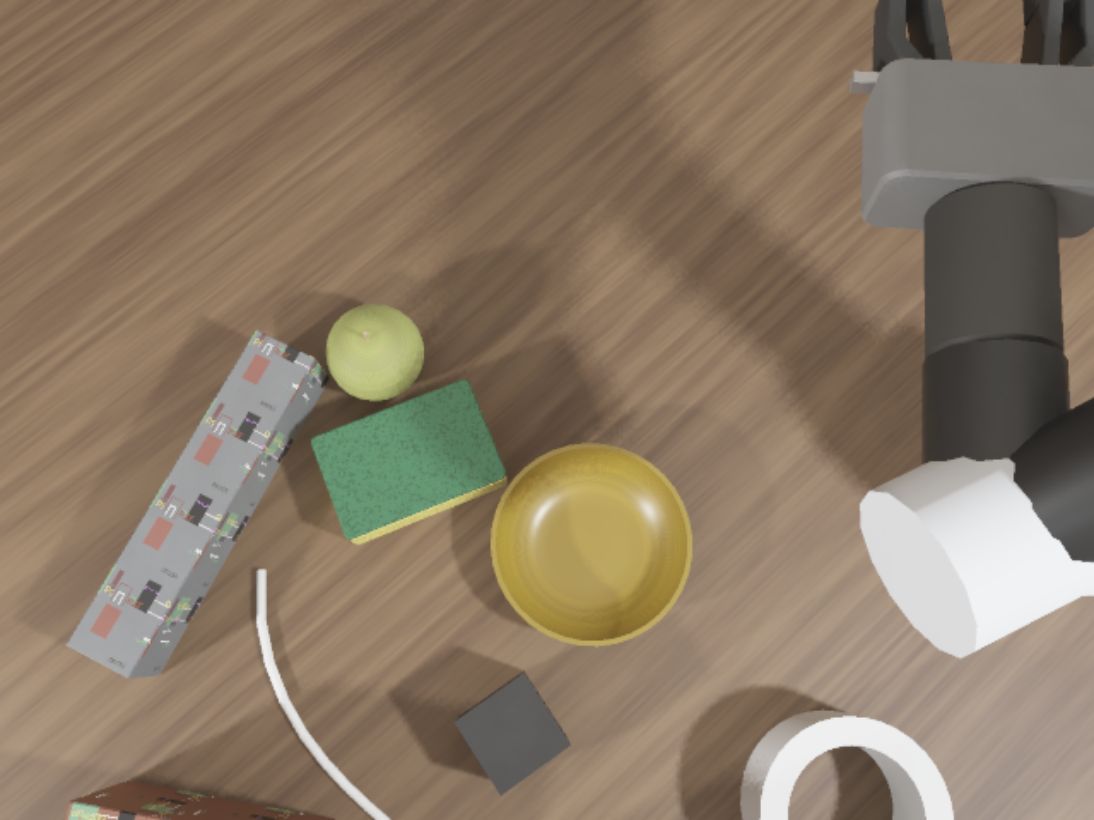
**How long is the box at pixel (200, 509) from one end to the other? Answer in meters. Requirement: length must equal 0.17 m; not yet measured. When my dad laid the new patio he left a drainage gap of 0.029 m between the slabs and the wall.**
0.207 m.

